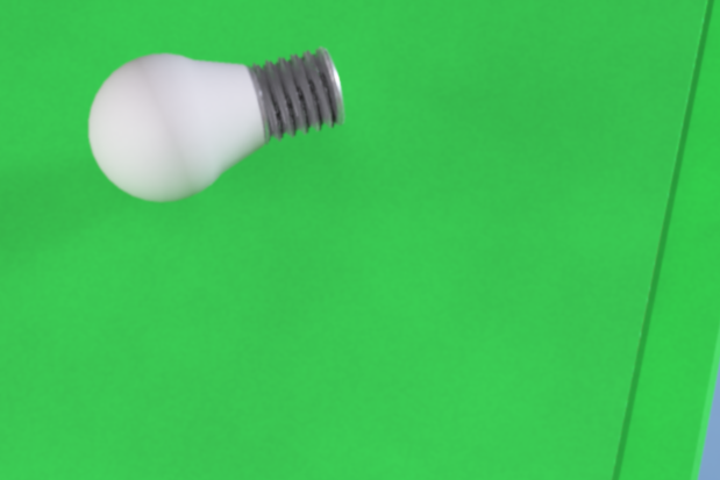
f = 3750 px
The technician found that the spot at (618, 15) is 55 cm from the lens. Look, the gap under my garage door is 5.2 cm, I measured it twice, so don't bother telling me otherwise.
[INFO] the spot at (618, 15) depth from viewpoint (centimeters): 55
